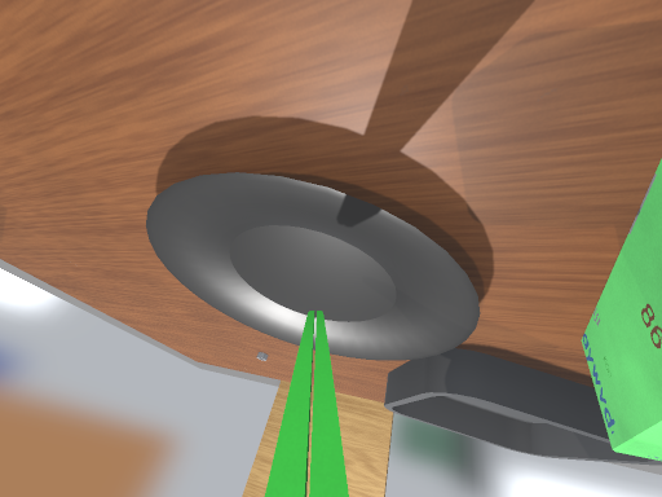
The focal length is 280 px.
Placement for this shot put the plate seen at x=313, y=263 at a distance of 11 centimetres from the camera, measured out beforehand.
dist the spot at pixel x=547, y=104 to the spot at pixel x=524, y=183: 1.8 centimetres
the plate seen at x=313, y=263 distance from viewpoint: 11 centimetres
